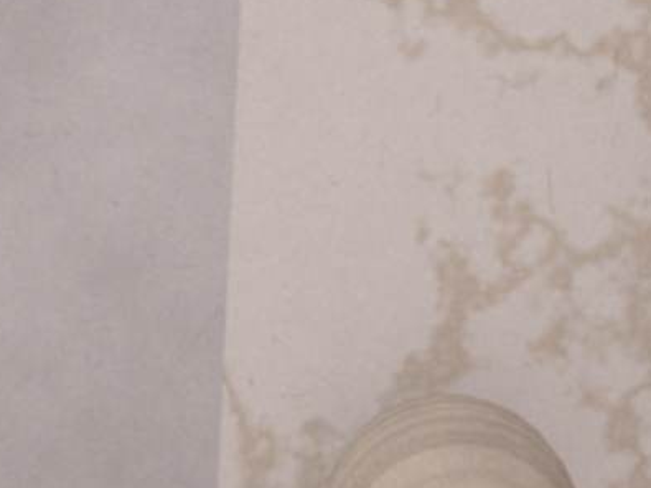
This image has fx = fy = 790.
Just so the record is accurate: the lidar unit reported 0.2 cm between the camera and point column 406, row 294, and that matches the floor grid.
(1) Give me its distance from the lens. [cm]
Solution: 0.2 cm can't be right. It looks like about 22.8 cm.
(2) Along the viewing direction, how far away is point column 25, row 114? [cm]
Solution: Approximately 22.7 cm
